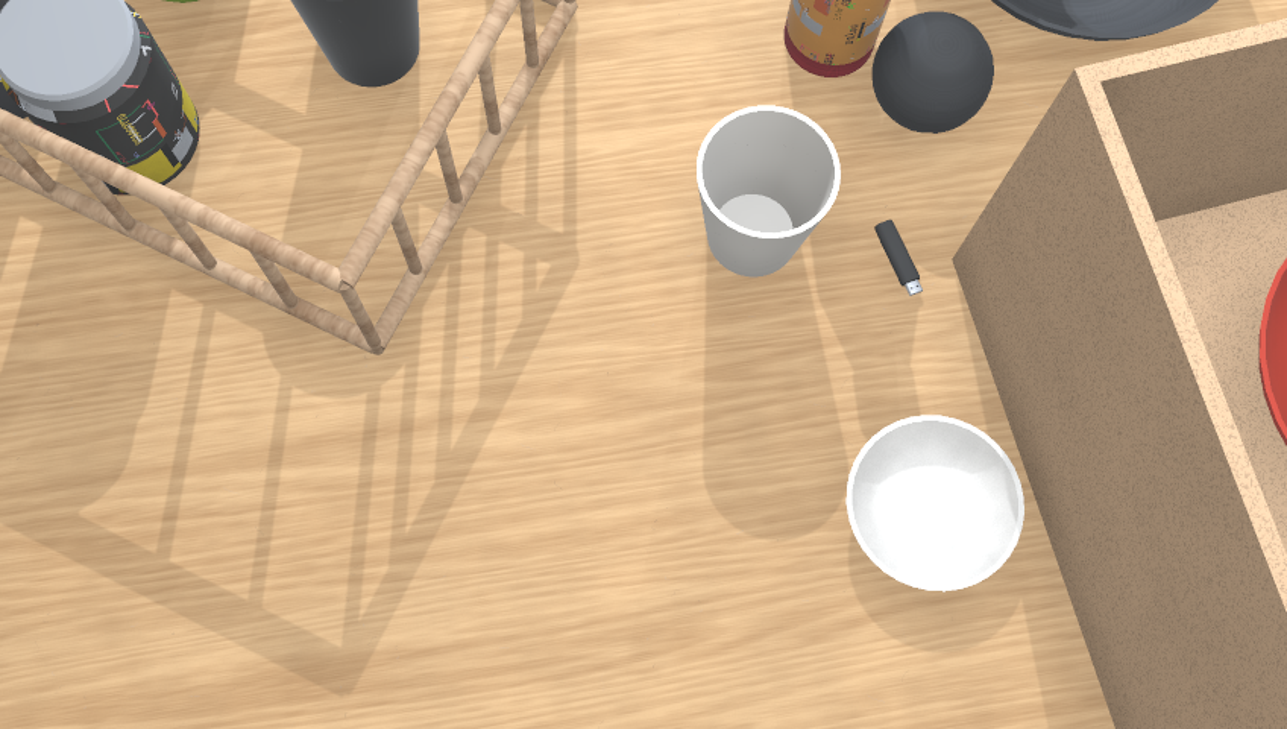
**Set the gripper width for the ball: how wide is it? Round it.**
0.06 m

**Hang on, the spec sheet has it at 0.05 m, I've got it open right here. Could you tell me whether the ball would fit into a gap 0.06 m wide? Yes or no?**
yes

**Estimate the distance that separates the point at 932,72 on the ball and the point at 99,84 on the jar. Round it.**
0.33 m

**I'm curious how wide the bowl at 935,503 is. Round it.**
0.07 m

